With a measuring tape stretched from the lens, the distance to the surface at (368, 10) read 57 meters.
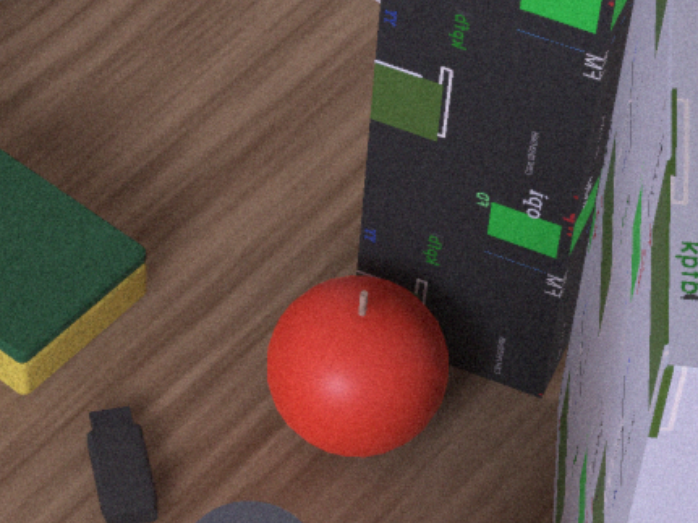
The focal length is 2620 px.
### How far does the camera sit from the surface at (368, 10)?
That 57 meters doesn't fit this picture. I'd estimate 1.025 meters.

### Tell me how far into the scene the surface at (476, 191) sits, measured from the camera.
0.843 meters

